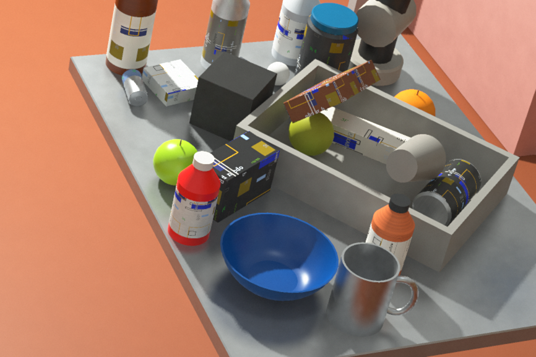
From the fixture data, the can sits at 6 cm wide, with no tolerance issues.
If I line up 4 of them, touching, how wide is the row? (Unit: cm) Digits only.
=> 24
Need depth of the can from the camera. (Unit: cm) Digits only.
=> 249
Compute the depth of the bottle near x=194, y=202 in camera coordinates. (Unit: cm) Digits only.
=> 236
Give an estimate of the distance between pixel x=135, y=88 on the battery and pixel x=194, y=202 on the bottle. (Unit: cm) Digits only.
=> 33
